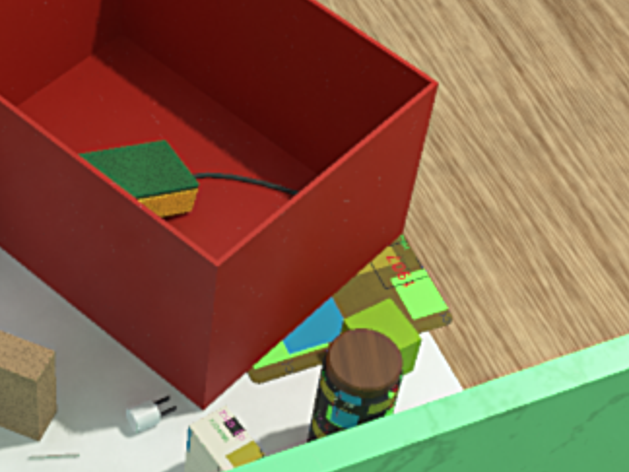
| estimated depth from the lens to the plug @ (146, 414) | 1481mm. |
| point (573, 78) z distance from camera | 2893mm. |
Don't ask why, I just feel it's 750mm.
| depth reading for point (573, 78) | 2893mm. |
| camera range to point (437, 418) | 877mm. |
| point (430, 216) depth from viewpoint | 2660mm. |
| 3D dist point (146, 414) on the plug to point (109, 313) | 109mm. |
